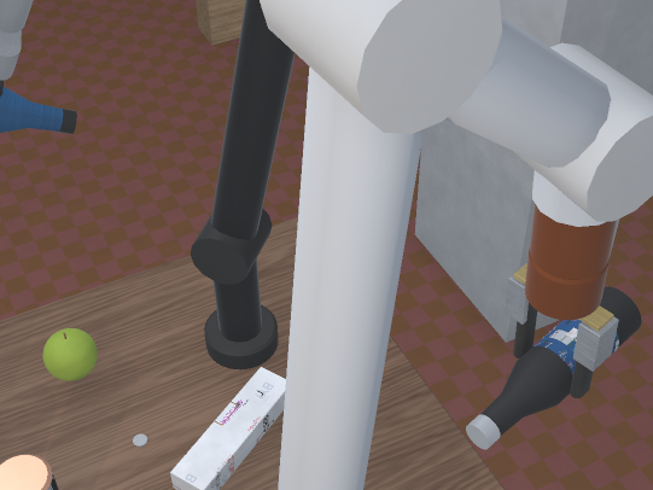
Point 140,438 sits 1232mm from the camera.
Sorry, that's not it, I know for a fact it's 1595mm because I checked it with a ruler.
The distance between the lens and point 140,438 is 1595mm.
